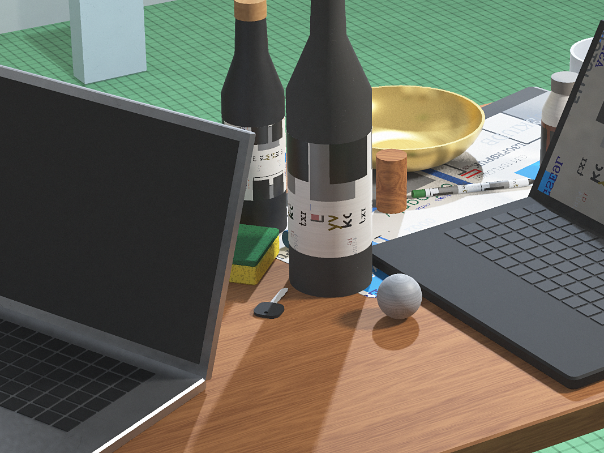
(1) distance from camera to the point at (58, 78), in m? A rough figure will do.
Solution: About 4.4 meters from the camera.
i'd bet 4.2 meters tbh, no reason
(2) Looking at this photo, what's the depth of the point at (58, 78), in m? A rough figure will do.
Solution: Around 4.4 meters.
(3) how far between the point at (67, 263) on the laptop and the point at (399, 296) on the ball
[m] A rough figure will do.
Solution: I get 0.3 meters.
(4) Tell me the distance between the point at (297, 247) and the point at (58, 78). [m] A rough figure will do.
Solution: Around 2.5 meters, point to point.
